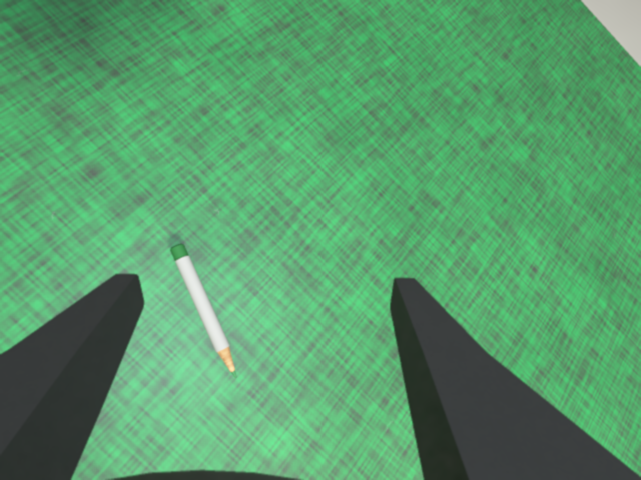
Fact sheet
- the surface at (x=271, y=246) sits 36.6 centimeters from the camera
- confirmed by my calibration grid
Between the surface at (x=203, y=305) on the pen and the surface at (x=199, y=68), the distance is 21.3 centimeters.
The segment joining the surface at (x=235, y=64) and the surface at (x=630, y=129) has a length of 51.6 centimeters.
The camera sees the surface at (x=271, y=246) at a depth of 36.6 centimeters.
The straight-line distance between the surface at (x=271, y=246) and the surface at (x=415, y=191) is 15.9 centimeters.
